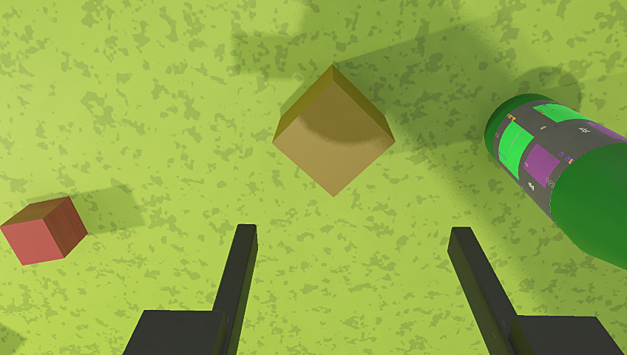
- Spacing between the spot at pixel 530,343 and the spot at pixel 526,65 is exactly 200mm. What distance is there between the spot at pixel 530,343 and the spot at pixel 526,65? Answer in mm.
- 200mm
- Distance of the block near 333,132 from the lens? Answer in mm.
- 209mm
